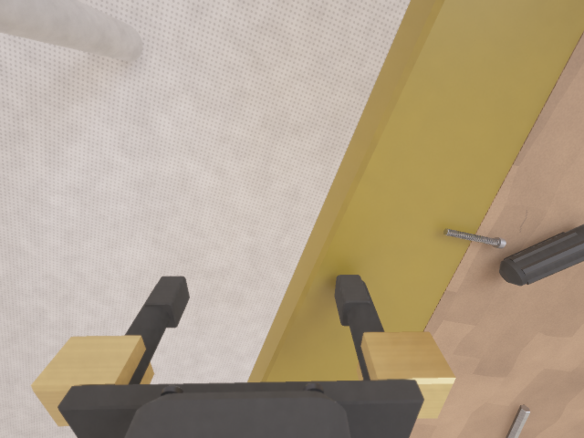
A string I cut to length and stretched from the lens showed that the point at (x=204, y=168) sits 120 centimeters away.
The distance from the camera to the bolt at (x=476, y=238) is 15 centimeters.
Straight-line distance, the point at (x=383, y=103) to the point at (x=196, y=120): 113 centimeters.
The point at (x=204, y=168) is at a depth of 120 centimeters.
